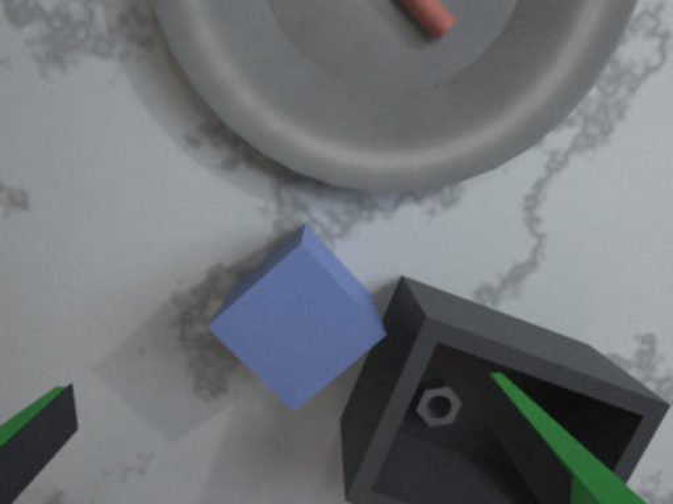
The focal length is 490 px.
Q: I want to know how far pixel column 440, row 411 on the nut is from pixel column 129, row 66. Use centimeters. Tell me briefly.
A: Somewhere around 21.6cm.
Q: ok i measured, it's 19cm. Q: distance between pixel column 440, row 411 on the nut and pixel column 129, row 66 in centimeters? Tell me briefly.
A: It comes to 19cm.
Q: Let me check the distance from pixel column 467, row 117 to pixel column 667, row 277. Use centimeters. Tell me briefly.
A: Straight line: 11.5cm.
